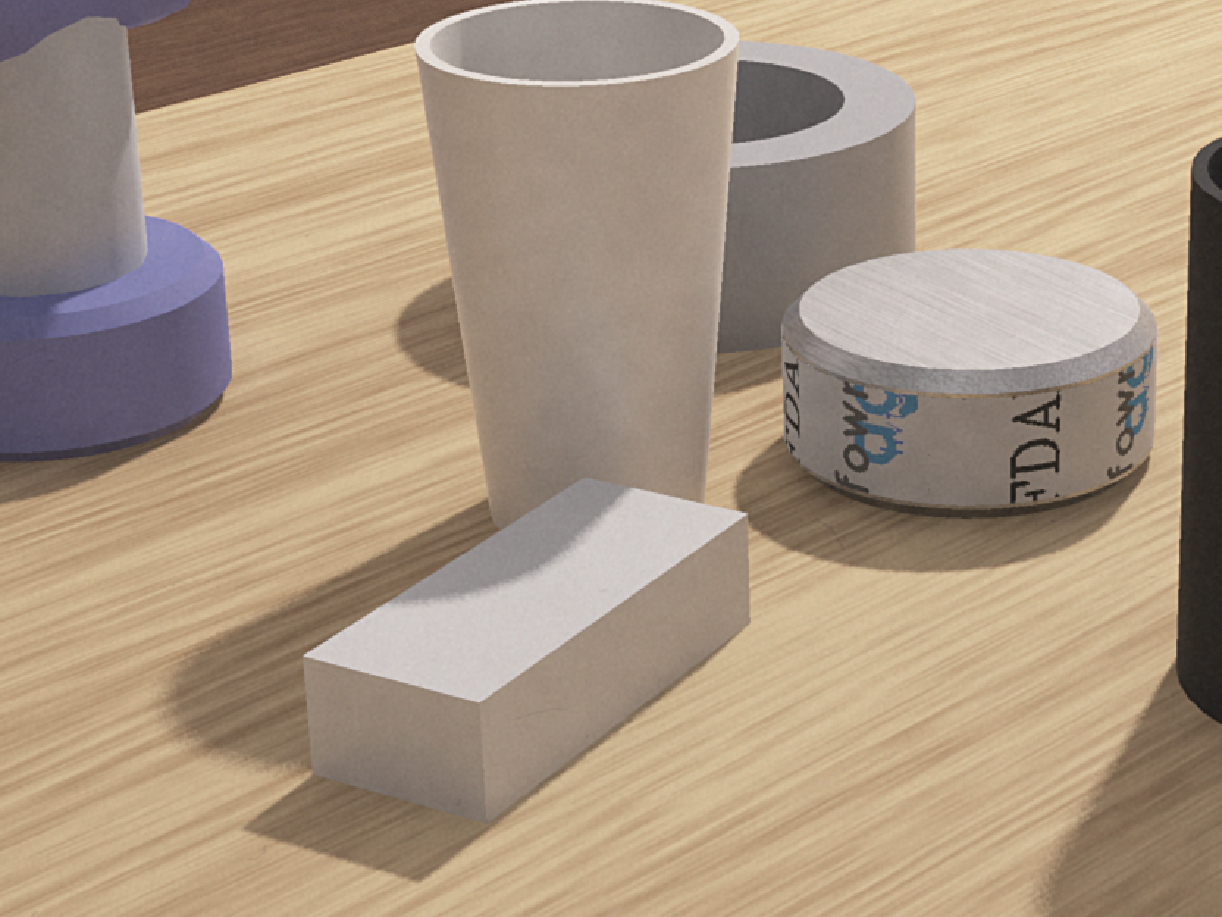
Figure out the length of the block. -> approximately 9.9 centimetres
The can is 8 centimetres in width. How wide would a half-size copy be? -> 4 centimetres
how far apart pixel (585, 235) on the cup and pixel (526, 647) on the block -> approximately 9.7 centimetres
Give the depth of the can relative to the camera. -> approximately 66.3 centimetres
